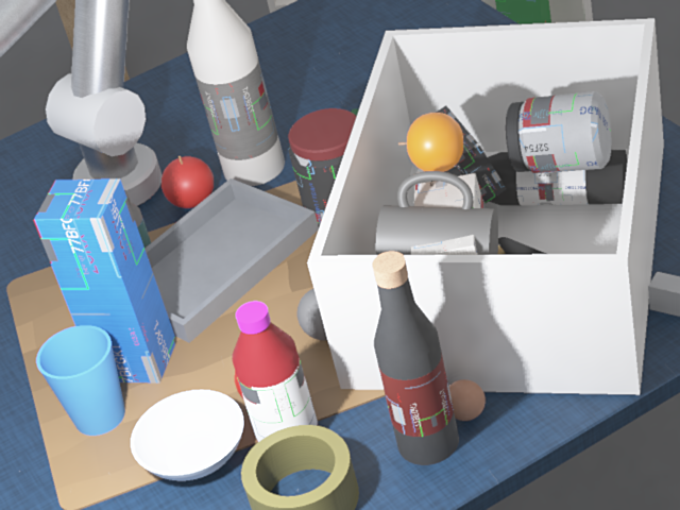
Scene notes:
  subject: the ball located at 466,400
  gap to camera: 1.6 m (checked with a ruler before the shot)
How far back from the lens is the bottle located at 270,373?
1.55 m
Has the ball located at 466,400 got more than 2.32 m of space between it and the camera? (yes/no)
no
